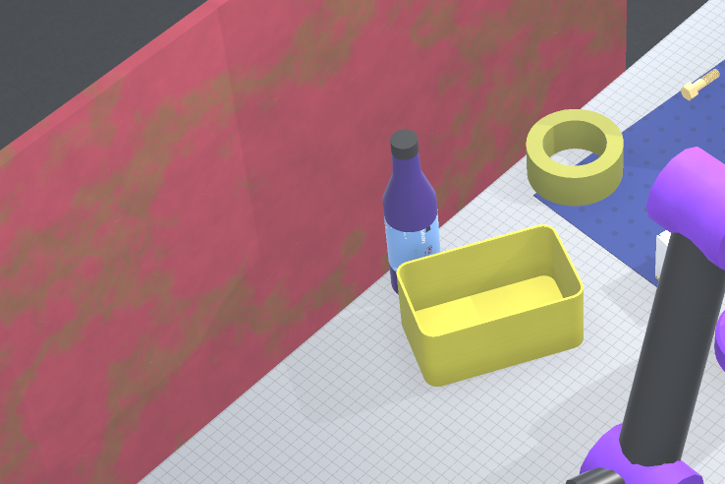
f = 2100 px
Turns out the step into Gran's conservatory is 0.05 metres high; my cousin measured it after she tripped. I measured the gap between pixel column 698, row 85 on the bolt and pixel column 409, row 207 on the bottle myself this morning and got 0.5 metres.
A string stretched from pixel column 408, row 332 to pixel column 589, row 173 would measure 0.3 metres.
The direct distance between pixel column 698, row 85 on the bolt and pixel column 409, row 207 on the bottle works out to 0.5 metres.
